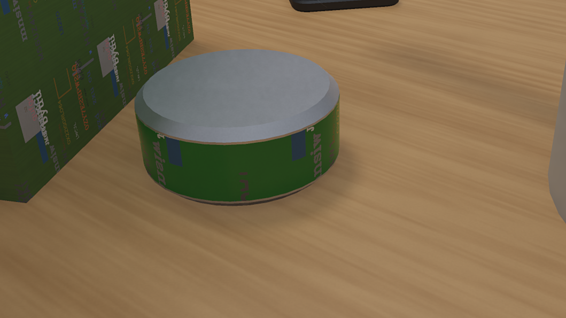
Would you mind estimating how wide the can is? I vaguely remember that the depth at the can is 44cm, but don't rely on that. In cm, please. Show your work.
Distance from the camera ≈ 26.5 cm
Endpoints: (139, 134), (339, 120)
Span in the image = √((339 − 139)² + (134 − 120)²) = 200 px
Focal length ≈ 660 px
Real span = distance from the camera × span in the image ÷ focal length = 26.5 × 200 ÷ 660 = 8.0 cm
